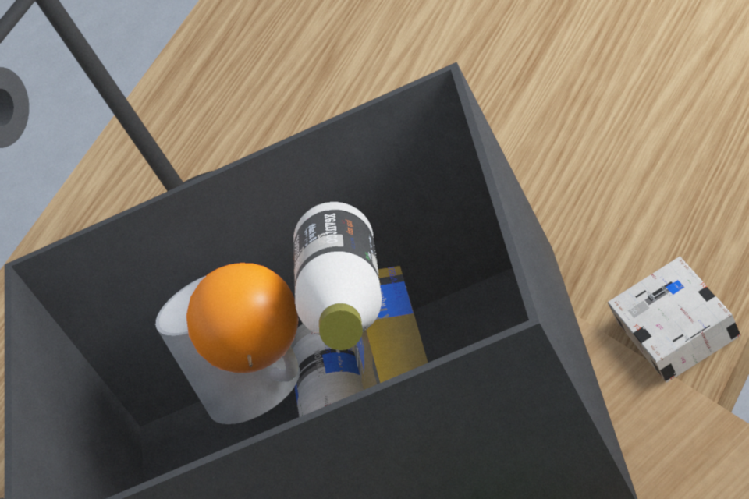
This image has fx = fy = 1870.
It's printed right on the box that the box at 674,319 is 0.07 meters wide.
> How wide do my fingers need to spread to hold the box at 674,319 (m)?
The width across the box at 674,319 works out to 0.07 meters.
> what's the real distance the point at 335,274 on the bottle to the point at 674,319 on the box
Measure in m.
Straight-line distance, the point at 335,274 on the bottle to the point at 674,319 on the box: 0.28 meters.
